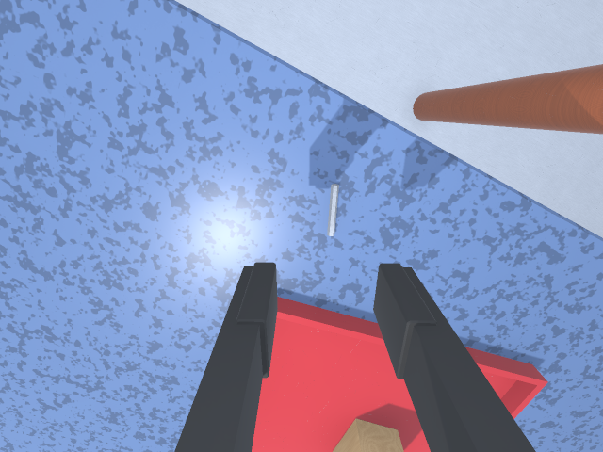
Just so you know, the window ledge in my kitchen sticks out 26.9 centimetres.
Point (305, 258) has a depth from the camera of 19.3 centimetres.
